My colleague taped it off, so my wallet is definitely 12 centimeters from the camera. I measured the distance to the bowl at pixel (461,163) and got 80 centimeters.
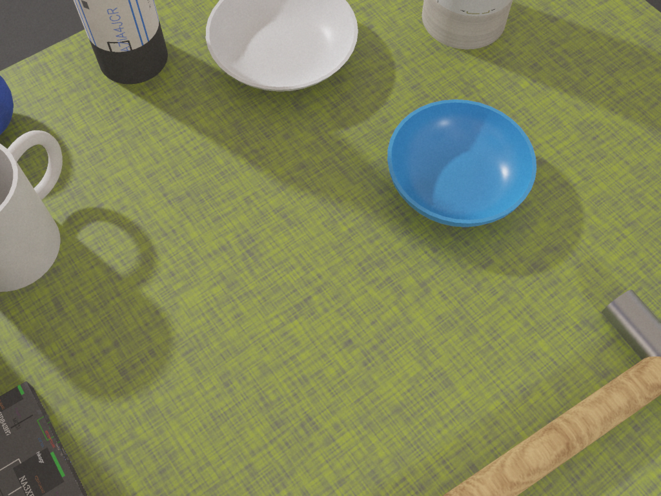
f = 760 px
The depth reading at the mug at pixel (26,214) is 68 centimeters.
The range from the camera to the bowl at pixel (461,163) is 80 centimeters.
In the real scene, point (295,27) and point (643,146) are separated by 41 centimeters, point to point.
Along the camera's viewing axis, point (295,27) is 89 centimeters out.
